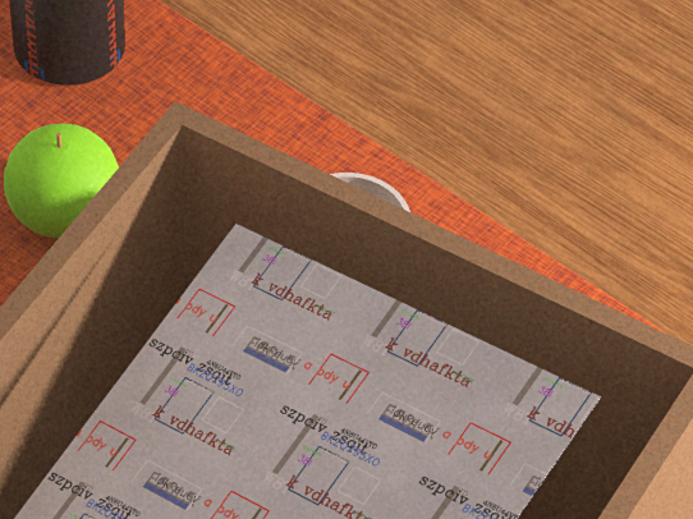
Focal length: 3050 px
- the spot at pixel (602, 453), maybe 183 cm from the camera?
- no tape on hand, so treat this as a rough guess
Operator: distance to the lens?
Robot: Its depth is about 148 cm.
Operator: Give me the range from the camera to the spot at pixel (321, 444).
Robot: It's 137 cm away.
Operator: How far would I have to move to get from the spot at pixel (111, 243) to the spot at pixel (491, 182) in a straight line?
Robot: Close to 130 cm.
